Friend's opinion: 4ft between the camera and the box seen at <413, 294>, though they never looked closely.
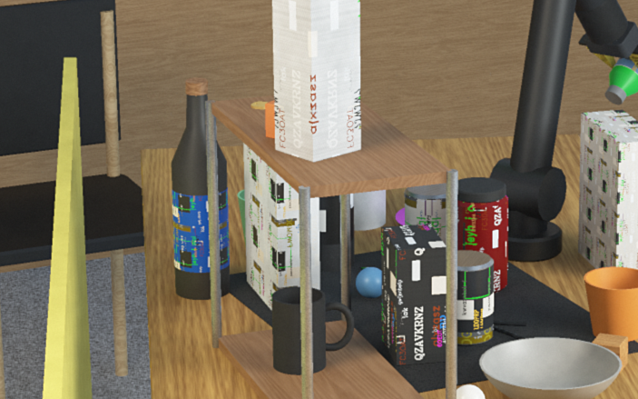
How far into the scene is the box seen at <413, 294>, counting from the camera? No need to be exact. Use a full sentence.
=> The box seen at <413, 294> is at a depth of 10ft.
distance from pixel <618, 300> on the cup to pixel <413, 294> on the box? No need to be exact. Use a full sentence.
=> Measured in 3D, the distance from pixel <618, 300> on the cup to pixel <413, 294> on the box is 1ft.
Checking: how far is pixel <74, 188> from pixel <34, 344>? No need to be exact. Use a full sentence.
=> Taking depth into account, pixel <74, 188> and pixel <34, 344> are 7ft apart.
